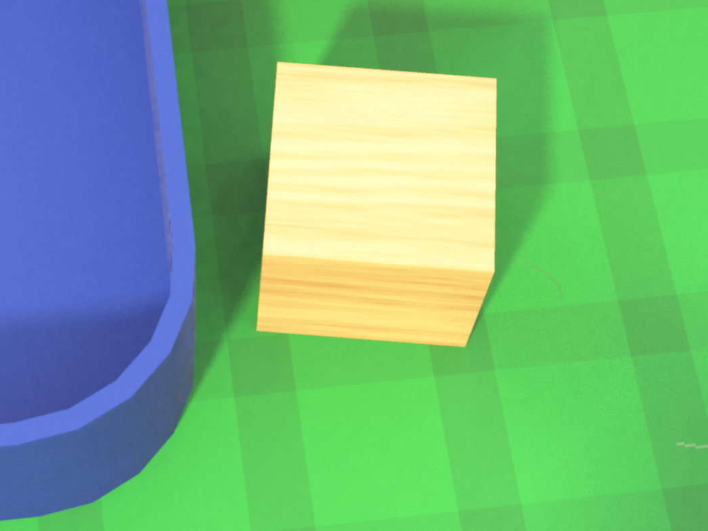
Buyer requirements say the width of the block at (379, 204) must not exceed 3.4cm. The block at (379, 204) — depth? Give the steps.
Real span ≈ 4.7 cm
Edges: (267, 196), (494, 213)
Span in the image = sqrt((494 - 267)^2 + (213 - 196)^2) = 228 px
Focal length ≈ 1660 px
Depth = focal length * real span / span in the image = 1660 * 4.7 / 228 = 34.2 cm
